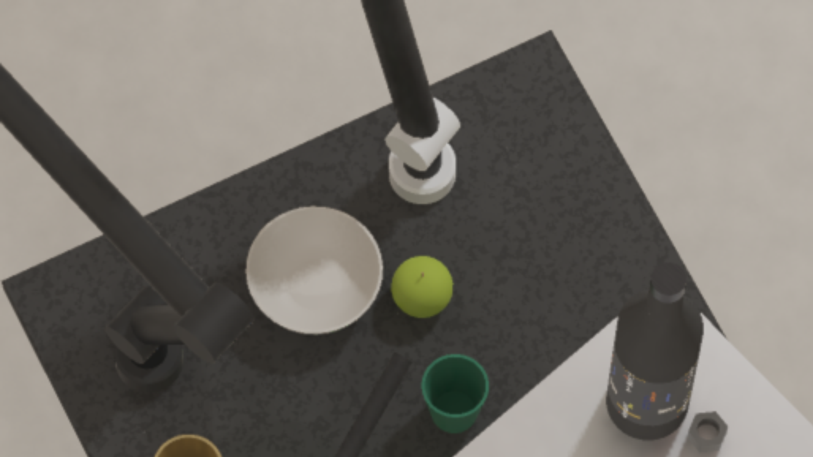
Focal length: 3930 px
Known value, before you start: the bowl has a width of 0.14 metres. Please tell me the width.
0.14 metres
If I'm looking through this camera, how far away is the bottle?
Roughly 3.32 metres
